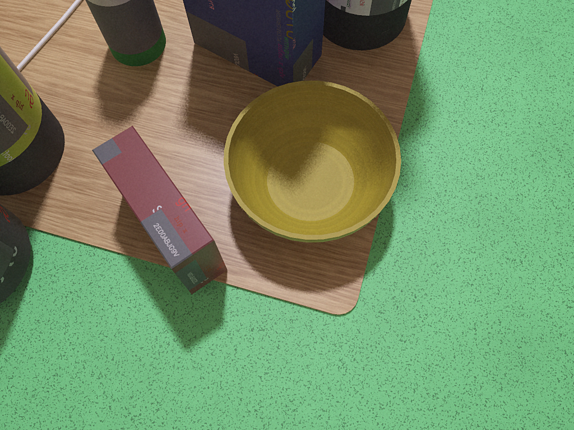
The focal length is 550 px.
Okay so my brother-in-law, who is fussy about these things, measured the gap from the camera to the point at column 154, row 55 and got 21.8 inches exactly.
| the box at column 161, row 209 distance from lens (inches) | 16.1 |
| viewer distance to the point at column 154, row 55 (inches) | 21.8 |
